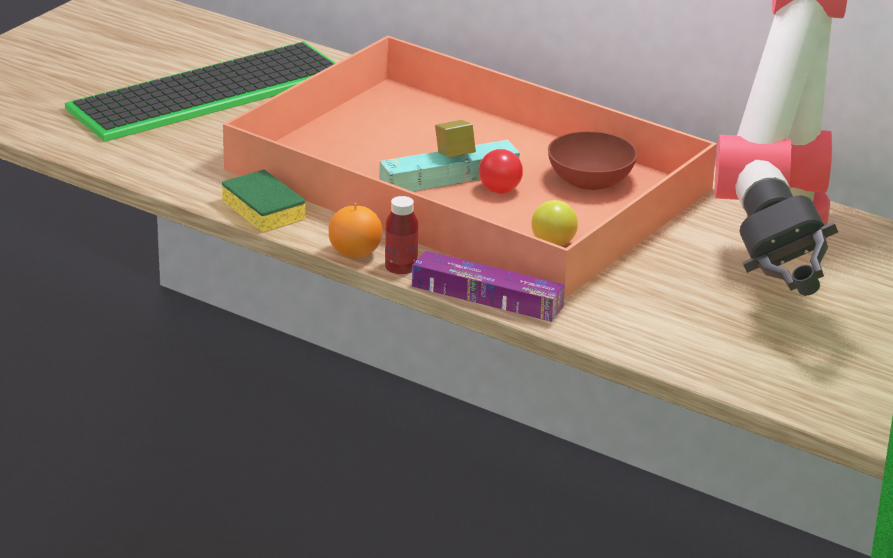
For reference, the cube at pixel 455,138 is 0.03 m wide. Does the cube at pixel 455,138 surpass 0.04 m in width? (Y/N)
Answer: N.
